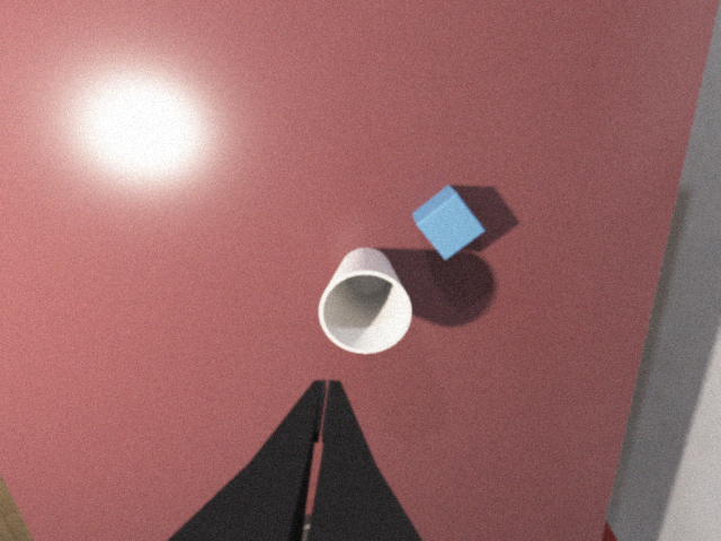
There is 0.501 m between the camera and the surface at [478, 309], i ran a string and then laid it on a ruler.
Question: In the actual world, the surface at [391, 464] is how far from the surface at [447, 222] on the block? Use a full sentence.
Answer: Taking depth into account, the surface at [447, 222] on the block and the surface at [391, 464] are 0.381 m apart.

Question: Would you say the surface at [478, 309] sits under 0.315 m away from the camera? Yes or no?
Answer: No

